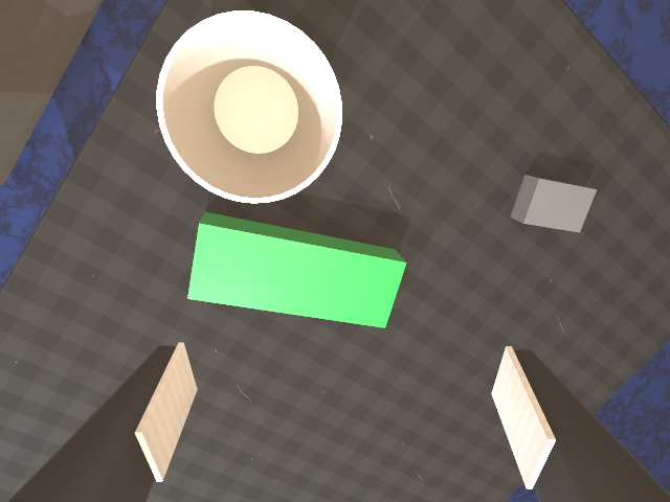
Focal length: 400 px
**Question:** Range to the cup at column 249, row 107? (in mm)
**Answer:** It's roughly 279 millimetres from the lens.

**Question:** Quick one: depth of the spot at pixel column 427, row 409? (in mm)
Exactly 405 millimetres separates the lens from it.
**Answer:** Using the given value, 405 millimetres.

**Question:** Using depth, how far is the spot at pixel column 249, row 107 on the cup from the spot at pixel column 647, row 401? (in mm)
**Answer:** Straight line: 2085 millimetres.

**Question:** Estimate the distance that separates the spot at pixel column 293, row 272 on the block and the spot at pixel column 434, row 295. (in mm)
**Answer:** 138 millimetres

